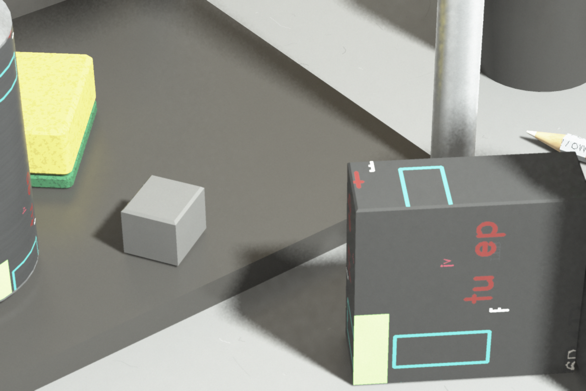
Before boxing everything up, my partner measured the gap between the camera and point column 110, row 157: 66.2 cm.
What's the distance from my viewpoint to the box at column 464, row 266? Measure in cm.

54.8 cm

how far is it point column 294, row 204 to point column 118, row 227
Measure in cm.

6.3 cm

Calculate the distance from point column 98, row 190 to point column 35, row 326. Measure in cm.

7.8 cm

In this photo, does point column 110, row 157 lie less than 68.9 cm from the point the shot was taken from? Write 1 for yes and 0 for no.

1

